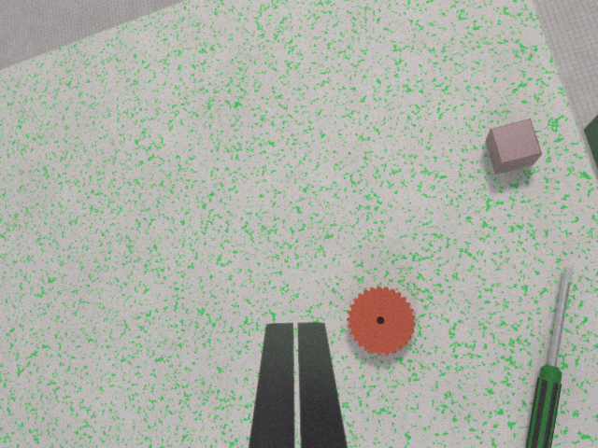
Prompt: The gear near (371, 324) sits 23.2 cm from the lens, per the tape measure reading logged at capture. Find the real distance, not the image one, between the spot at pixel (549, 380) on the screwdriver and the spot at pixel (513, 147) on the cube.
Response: 11.1 cm

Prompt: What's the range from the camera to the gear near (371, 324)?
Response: 23.2 cm

